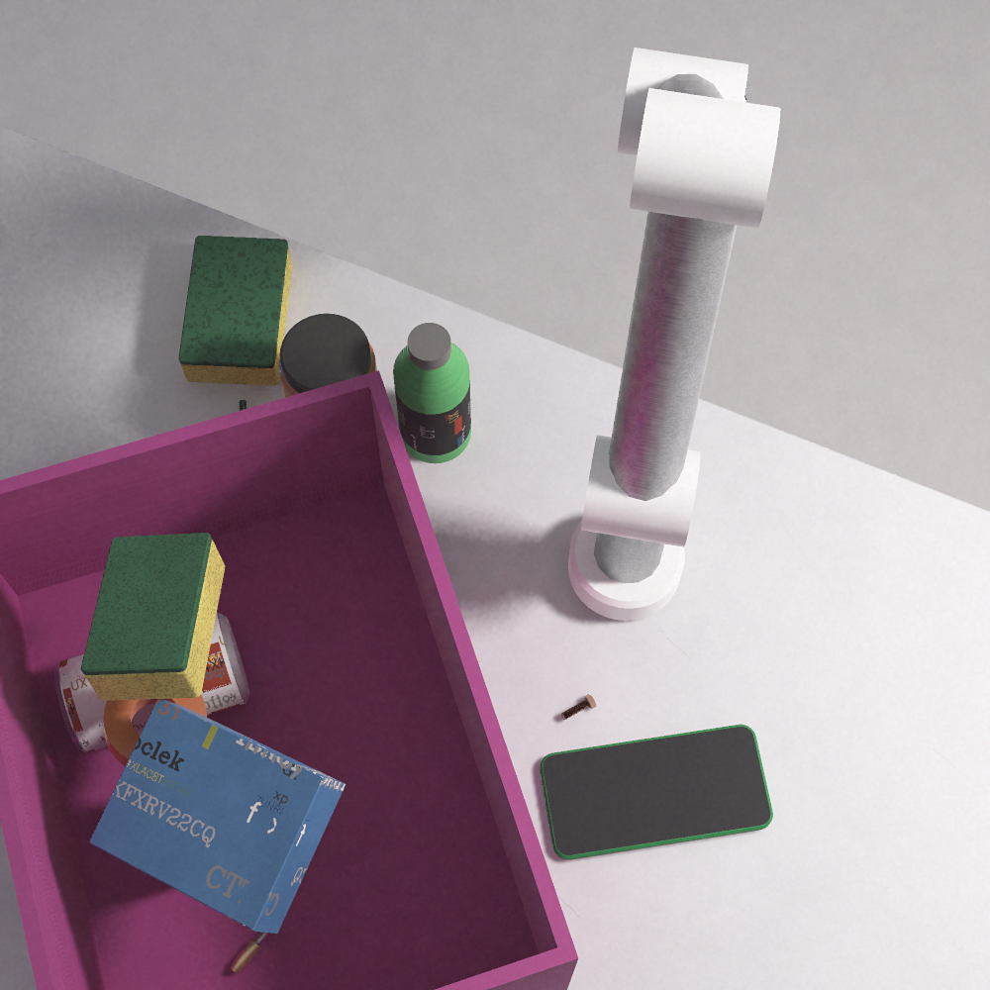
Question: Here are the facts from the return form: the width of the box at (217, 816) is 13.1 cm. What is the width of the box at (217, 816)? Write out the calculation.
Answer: Physical size ≈ 13.1 cm, as given
There's nothing to calculate: the width is 13.1 cm.
